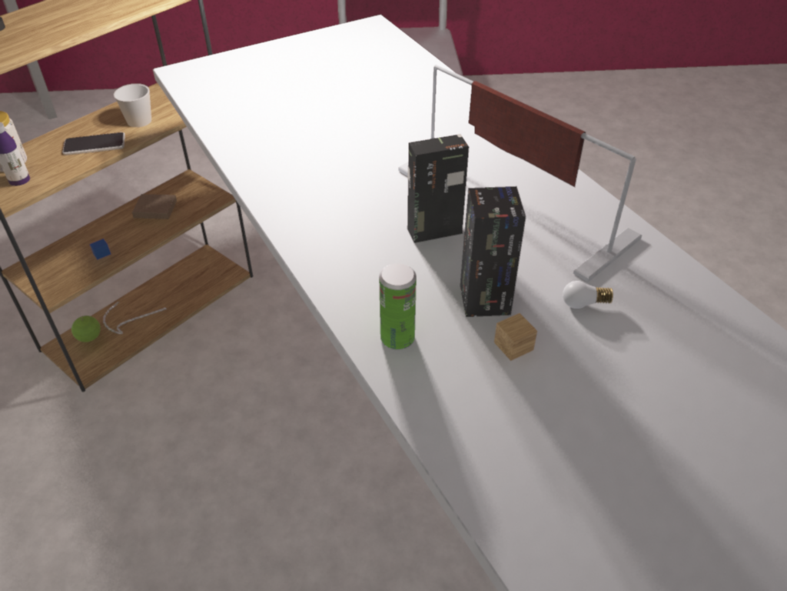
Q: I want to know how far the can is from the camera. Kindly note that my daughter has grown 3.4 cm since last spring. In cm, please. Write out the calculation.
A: Physical span ≈ 5.1 cm
Opposite edges: (380, 306), (415, 306)
Apparent span = 415 − 380 = 35 px
Focal length ≈ 740 px
Depth = focal length × physical span ÷ apparent span = 740 × 5.1 ÷ 35 = 107.8 cm
